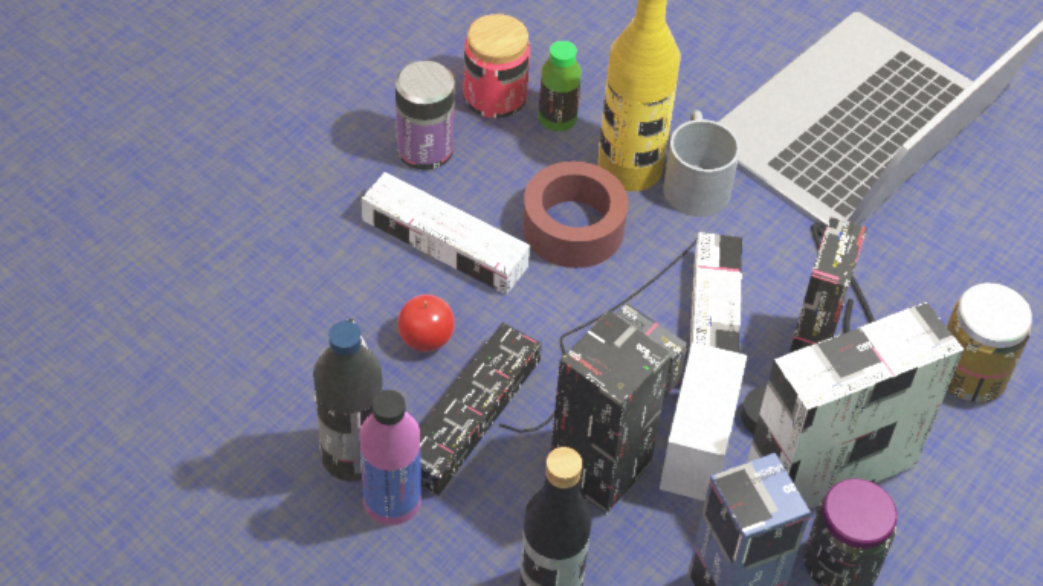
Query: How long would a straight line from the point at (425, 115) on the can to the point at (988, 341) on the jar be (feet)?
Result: ~2.1 feet
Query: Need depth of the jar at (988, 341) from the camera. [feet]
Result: ~5.5 feet
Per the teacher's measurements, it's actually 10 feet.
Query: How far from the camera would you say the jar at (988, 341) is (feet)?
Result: 10 feet
